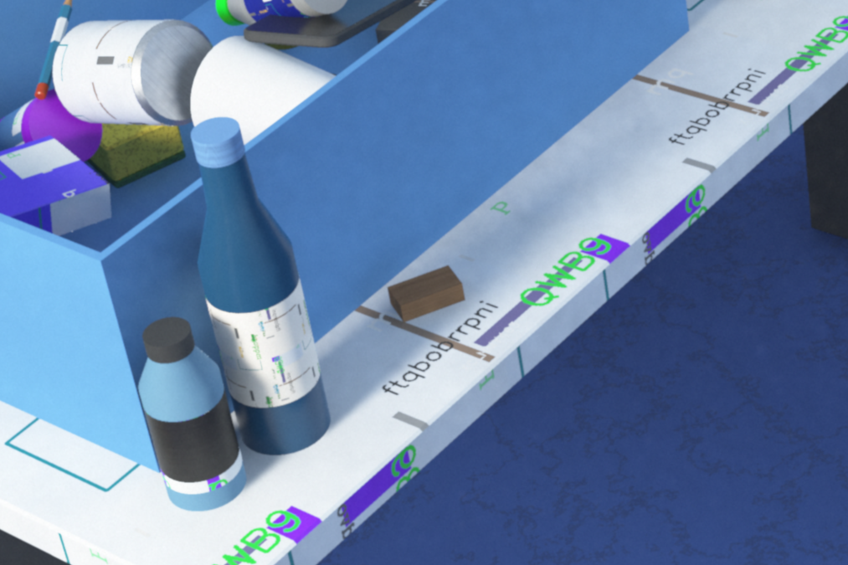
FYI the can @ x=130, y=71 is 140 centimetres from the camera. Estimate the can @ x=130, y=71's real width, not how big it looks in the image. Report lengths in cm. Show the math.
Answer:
Depth = 140.0 cm (from the question)
Endpoints: (130, 123), (134, 20)
Apparent size = √((134 − 130)² + (123 − 20)²) = 103 px
Focal length ≈ 2600 px
Real size = depth × apparent size / focal length = 140.0 × 103 / 2600 = 5.5 cm
